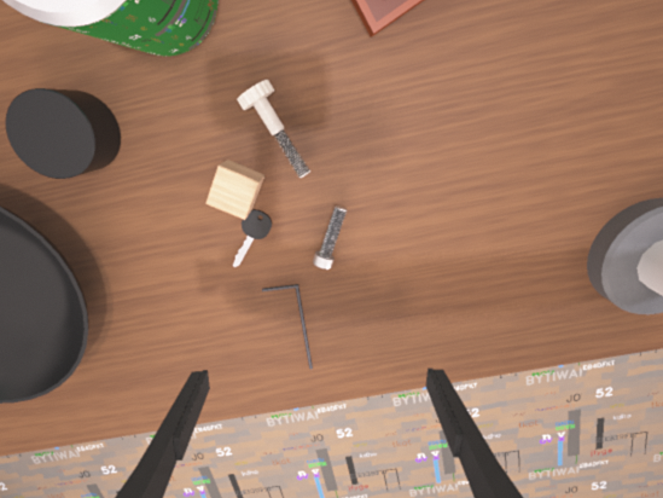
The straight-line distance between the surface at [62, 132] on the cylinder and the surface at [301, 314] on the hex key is 21 centimetres.
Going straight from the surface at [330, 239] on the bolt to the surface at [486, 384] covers 101.6 centimetres.
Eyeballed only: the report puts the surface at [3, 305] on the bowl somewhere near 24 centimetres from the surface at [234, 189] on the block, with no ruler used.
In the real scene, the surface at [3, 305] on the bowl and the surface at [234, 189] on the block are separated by 23.1 centimetres, point to point.
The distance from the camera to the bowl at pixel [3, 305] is 30.6 centimetres.
